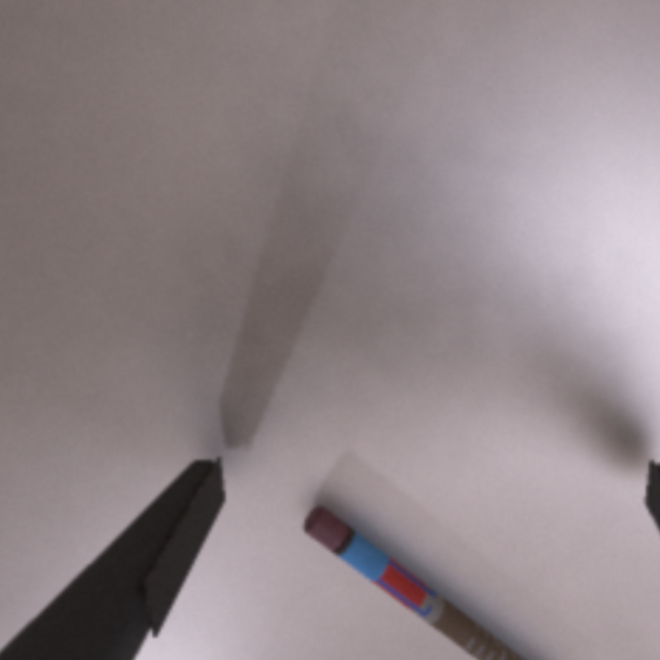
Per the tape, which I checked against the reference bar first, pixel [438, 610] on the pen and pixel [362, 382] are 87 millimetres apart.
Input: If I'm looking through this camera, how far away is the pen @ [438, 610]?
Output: The pen @ [438, 610] is at a depth of 212 millimetres.
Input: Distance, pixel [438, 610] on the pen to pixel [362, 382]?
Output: The direct distance between pixel [438, 610] on the pen and pixel [362, 382] works out to 87 millimetres.
